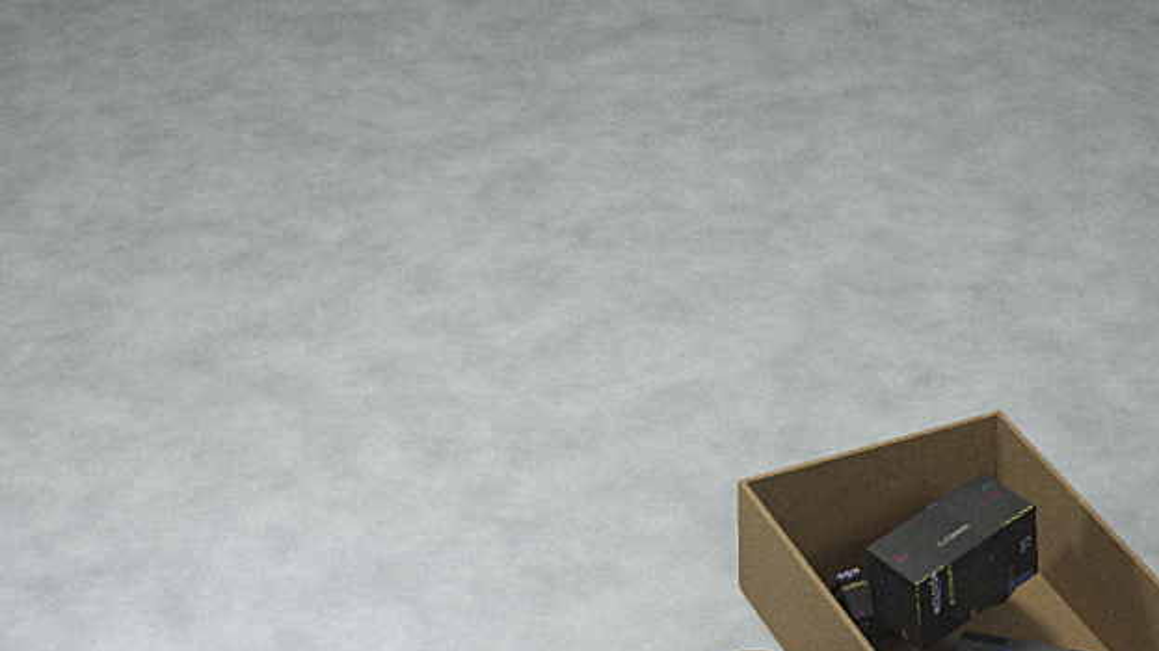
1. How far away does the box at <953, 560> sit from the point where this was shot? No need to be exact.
198 centimeters
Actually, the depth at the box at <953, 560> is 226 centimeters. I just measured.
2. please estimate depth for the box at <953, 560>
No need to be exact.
226 centimeters
